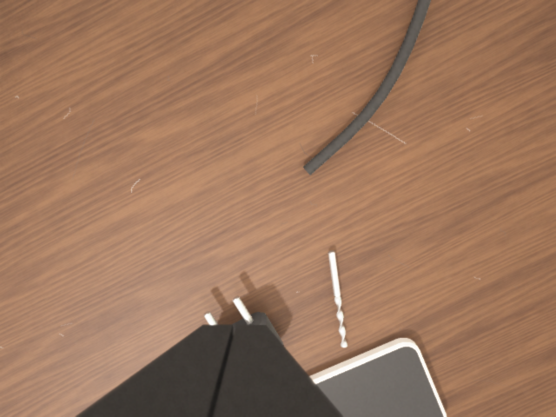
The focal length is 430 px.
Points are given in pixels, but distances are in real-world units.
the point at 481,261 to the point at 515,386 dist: 9.5 cm
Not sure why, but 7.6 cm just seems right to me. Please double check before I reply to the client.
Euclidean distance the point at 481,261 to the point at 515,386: 9.5 cm
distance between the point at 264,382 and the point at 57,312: 21.6 cm
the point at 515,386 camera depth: 28.6 cm
